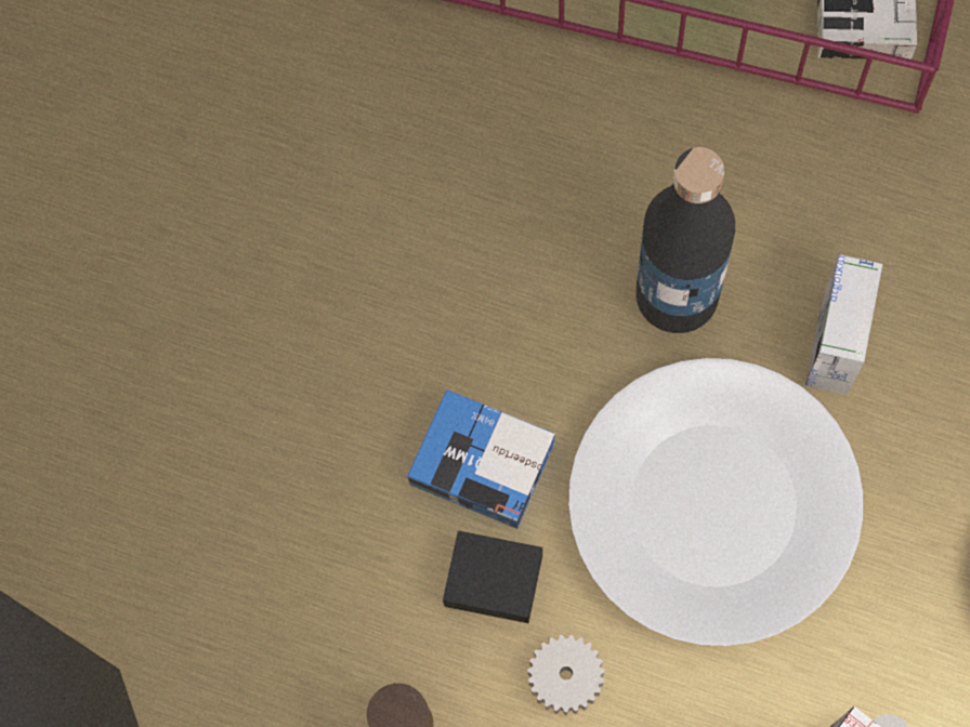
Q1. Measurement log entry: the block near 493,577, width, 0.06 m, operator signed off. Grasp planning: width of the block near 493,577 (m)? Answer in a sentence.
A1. The block near 493,577 measures 0.06 m across.

